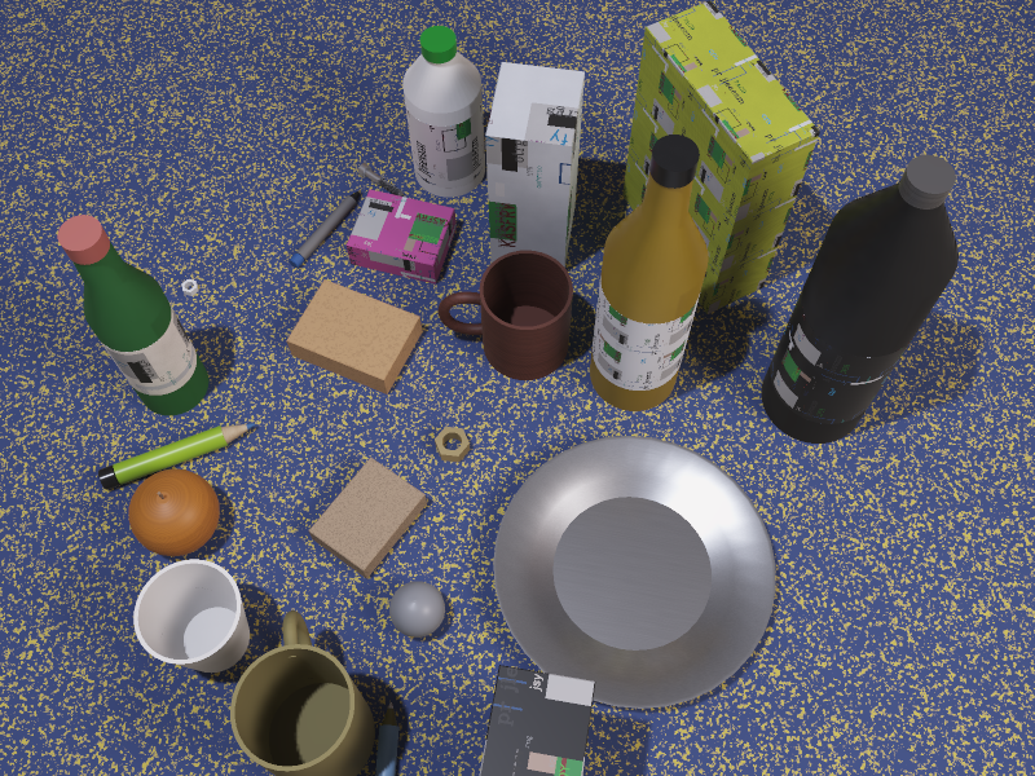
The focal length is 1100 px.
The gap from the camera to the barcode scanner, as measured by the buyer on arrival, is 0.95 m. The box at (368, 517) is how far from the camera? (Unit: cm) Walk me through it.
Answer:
Physical span ~ 8.0 cm
Opposite edges: (337, 555), (399, 477)
Span in the image = sqrt((399 - 337)**2 + (555 - 477)**2) = 100 px
Distance from the camera = focal length * physical span / span in the image = 1100 * 8.0 / 100 = 88.0 cm
